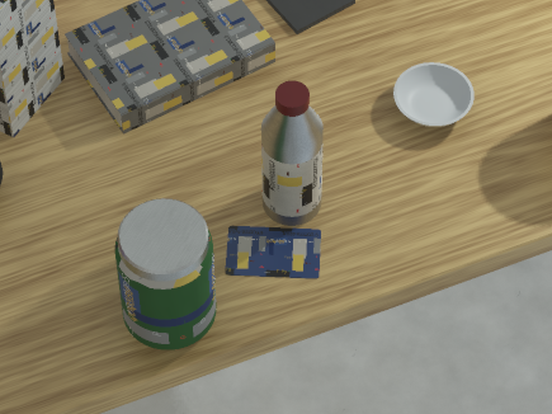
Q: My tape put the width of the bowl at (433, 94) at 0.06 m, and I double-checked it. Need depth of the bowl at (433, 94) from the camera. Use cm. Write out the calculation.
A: Physical size ~ 6.0 cm (your figure)
Opposite edges: (394, 94), (473, 94)
Size in the image = 473 - 394 = 79 px
Focal length ~ 1950 px
Depth = focal length * physical size / size in the image = 1950 * 6.0 / 79 = 148.1 cm
